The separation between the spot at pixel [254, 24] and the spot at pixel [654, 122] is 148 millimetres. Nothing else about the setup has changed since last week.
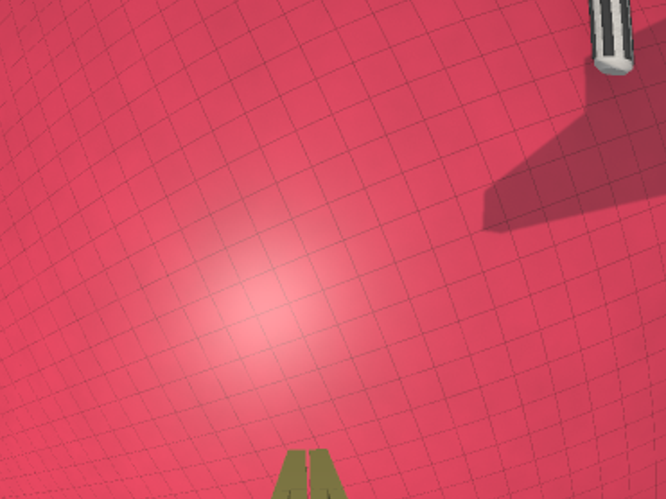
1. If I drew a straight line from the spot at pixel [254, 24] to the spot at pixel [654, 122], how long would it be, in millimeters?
Straight line: 148 millimetres.
